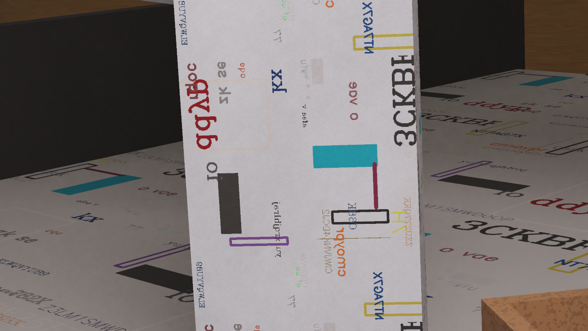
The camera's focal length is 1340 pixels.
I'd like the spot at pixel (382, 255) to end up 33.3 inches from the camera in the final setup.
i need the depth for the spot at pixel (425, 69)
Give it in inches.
49.1 inches
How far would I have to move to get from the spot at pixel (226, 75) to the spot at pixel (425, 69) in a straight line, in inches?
33.4 inches
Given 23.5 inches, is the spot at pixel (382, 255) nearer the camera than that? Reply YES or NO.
YES
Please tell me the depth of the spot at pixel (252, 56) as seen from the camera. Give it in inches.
16.2 inches
